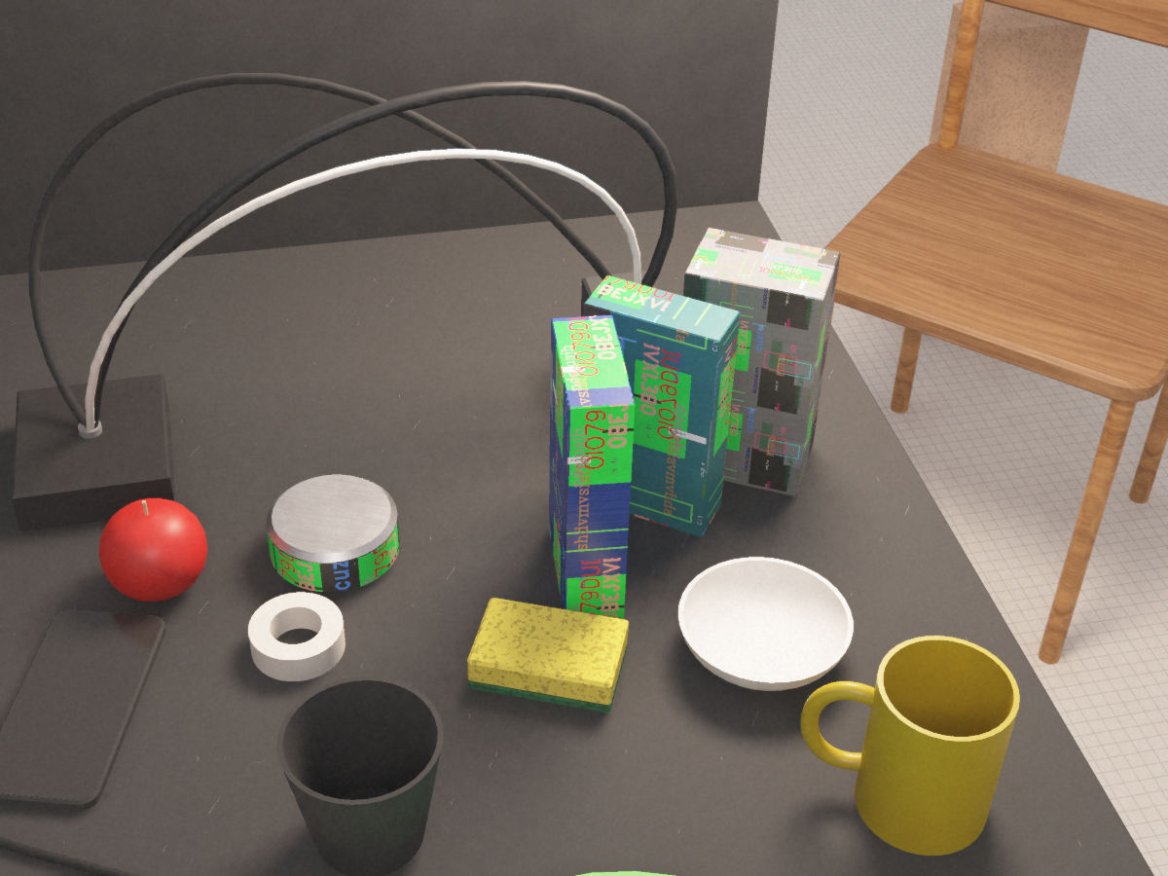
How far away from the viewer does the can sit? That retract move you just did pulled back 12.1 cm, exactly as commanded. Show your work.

Real span ≈ 8.3 cm
Edges: (268, 538), (398, 529)
Span in the image = √((398 - 268)² + (538 - 529)²) = 130 px
Focal length ≈ 1610 px
Depth = focal length · real span / span in the image = 1610 · 8.3 / 130 = 102.8 cm
